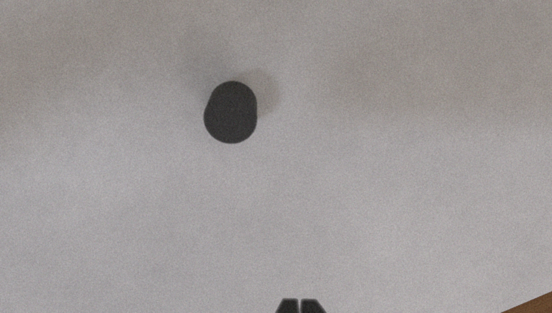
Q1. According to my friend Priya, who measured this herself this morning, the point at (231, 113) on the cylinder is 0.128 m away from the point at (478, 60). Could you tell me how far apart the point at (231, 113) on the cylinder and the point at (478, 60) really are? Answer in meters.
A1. 0.128 m

